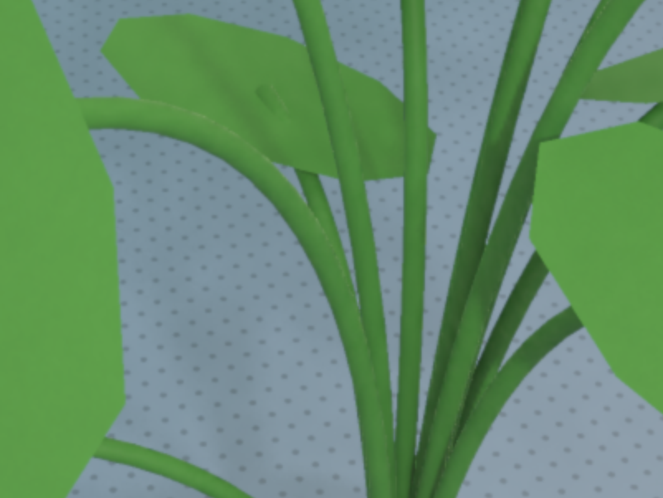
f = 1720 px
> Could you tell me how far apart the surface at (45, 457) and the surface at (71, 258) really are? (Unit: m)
Roughly 0.021 m.
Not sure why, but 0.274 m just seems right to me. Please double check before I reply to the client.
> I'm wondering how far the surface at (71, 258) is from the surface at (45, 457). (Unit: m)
Roughly 0.021 m.
